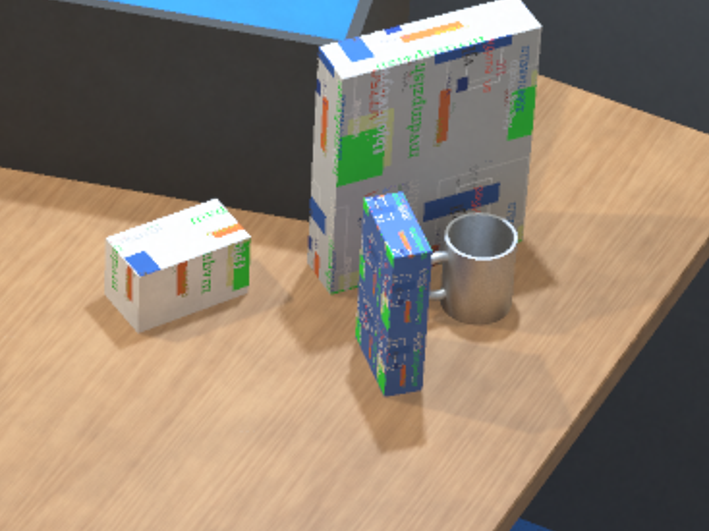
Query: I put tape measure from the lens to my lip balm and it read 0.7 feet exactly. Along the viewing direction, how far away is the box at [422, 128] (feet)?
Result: 15.8 feet.
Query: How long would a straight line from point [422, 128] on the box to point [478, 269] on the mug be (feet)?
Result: 0.5 feet.
